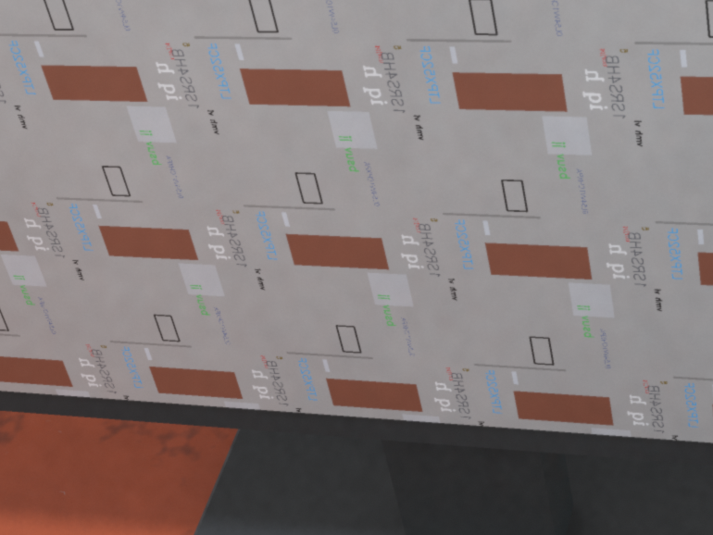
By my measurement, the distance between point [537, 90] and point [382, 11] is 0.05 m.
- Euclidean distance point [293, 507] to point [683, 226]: 0.247 m
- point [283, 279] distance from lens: 0.668 m
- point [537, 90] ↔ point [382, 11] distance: 0.05 m
